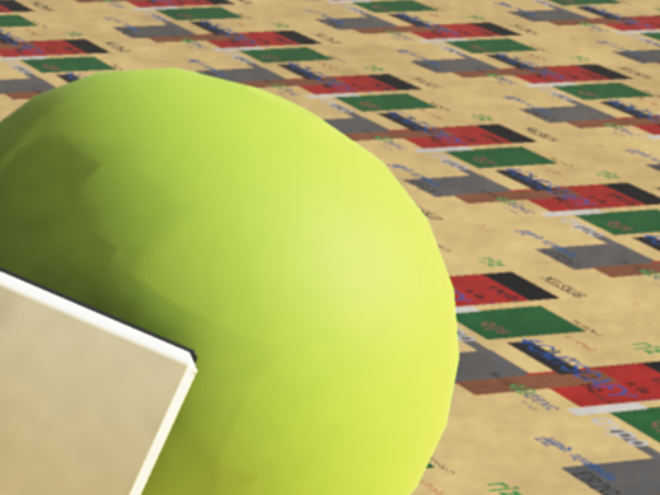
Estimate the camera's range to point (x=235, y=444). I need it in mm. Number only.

302

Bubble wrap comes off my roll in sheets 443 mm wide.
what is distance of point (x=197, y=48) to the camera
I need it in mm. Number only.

2140

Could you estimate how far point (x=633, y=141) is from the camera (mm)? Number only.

1902

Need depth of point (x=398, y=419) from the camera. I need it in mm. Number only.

313

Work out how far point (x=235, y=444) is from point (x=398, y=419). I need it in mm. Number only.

20

